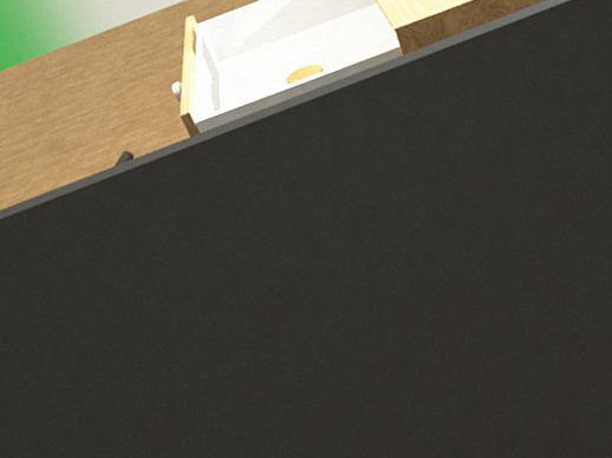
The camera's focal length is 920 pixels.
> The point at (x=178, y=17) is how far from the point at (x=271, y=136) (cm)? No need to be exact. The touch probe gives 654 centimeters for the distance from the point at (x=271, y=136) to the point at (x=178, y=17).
654 centimeters
